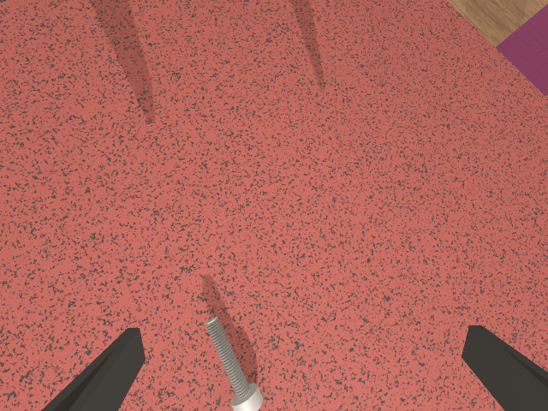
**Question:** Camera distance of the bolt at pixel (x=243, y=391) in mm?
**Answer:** Around 128 mm

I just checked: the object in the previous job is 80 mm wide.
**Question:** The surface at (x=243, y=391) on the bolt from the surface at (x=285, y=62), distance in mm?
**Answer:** Around 211 mm

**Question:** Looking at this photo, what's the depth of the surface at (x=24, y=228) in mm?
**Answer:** Around 141 mm

